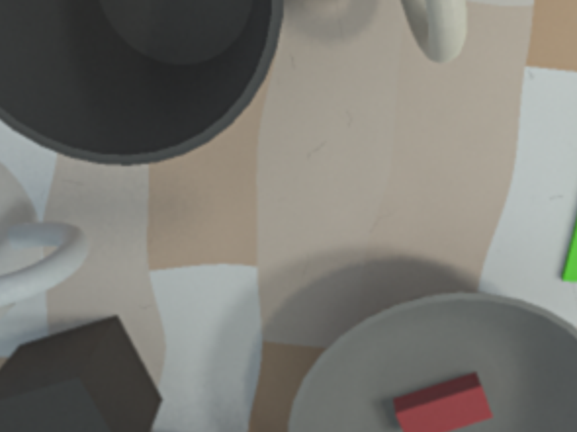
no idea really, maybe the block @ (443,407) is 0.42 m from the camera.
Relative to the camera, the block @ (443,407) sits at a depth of 0.289 m.
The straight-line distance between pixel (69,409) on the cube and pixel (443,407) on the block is 0.162 m.
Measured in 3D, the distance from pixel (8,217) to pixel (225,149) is 0.089 m.
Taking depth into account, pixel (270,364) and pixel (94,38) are 0.162 m apart.
